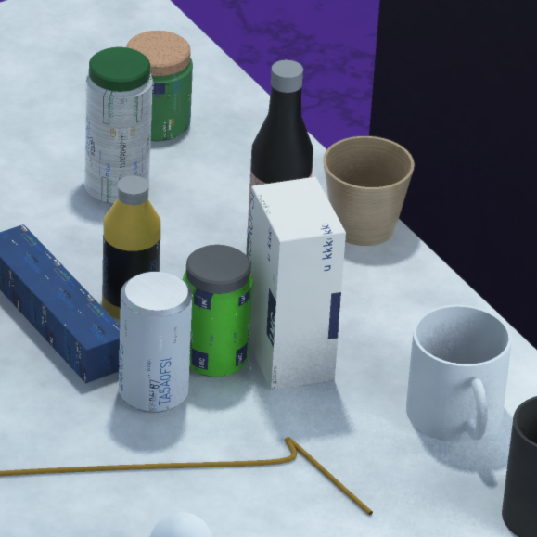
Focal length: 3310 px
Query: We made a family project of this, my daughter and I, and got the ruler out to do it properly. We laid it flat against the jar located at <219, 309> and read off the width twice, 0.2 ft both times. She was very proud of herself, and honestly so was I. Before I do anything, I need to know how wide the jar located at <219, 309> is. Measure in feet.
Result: 0.2 ft.
